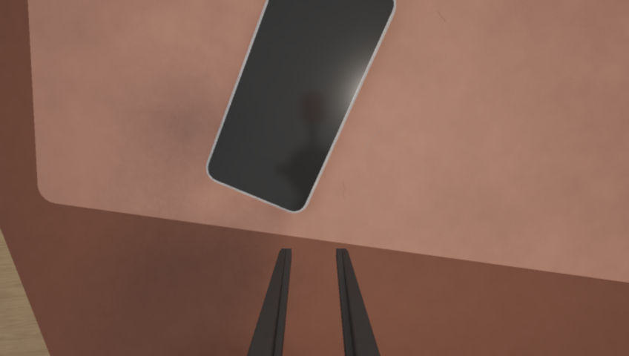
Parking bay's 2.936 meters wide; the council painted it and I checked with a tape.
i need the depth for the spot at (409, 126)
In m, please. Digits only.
0.209
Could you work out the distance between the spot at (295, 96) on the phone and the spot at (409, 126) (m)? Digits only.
0.081
